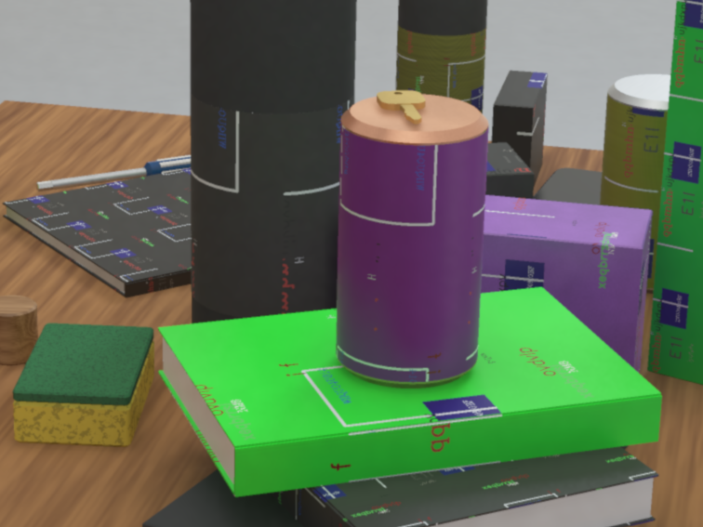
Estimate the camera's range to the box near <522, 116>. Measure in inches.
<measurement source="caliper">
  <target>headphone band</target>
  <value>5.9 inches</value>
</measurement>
about 56.8 inches
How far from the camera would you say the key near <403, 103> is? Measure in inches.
about 37.9 inches
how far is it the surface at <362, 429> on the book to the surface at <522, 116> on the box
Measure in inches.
about 21.5 inches
